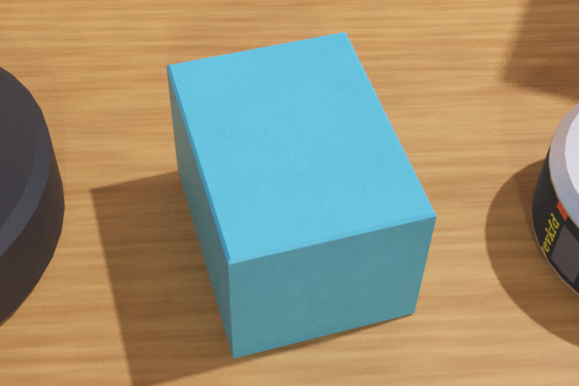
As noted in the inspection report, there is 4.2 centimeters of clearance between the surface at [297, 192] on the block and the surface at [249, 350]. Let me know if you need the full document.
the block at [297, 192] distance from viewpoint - 20.3 centimeters.
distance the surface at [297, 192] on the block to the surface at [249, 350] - 4.2 centimeters.
